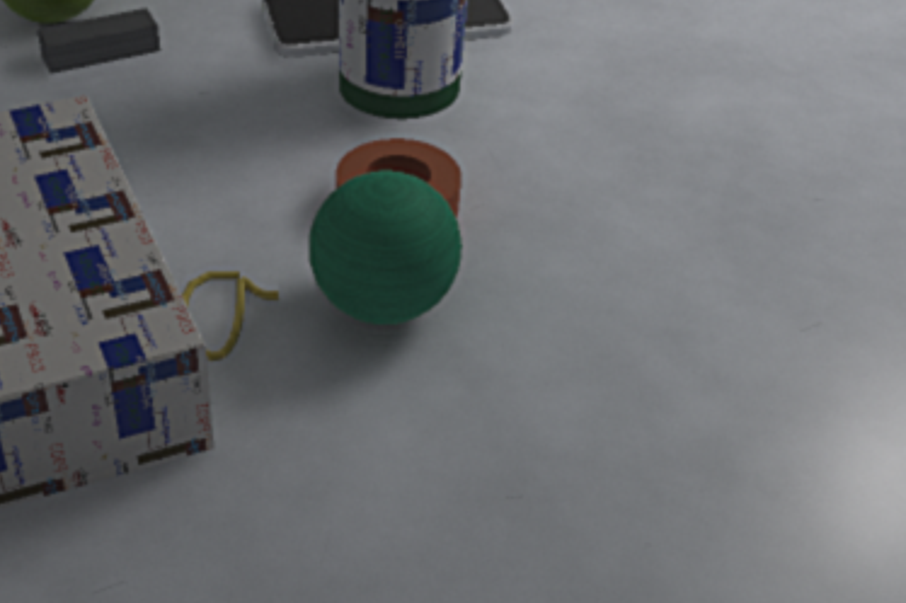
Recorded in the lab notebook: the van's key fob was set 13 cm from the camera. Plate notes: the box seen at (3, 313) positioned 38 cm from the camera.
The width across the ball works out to 5 cm.
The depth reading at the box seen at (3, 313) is 38 cm.
